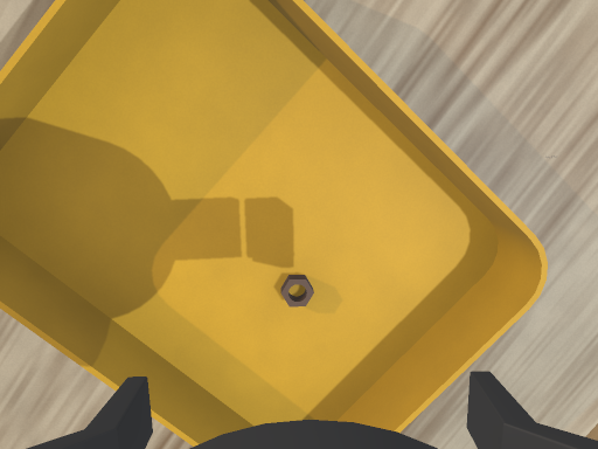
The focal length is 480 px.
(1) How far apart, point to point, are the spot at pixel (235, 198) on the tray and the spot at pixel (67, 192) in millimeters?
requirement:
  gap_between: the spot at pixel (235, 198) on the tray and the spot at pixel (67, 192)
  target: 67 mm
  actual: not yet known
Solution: Approximately 71 millimetres.
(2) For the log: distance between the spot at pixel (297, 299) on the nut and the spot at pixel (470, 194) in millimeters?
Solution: Approximately 88 millimetres.
